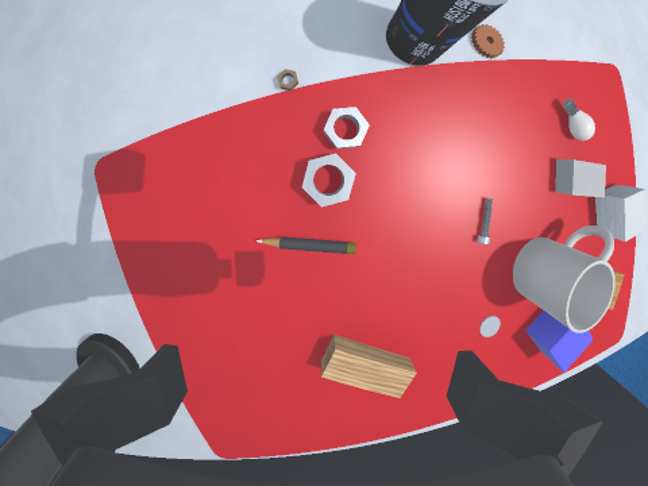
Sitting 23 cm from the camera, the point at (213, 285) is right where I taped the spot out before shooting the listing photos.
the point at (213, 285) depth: 23 cm
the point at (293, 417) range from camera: 26 cm
